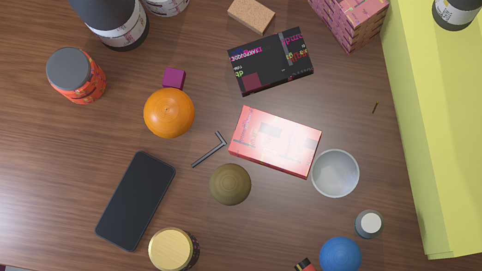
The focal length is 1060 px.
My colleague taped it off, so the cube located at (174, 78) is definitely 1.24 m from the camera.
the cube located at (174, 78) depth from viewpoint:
1.24 m
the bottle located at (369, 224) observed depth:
1.17 m
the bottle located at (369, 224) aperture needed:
0.03 m
